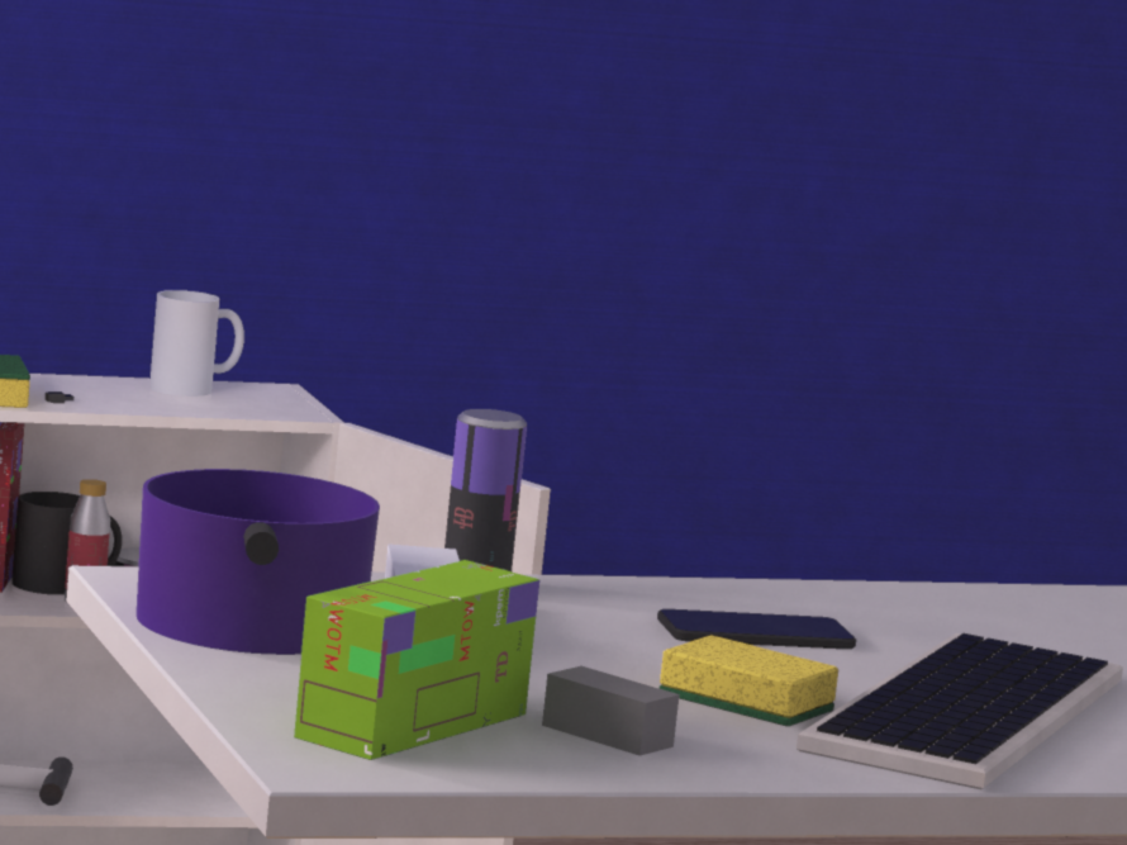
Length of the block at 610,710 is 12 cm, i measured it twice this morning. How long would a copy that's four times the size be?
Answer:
48 cm.
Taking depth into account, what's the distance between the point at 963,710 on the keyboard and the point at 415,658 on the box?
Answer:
56 cm.
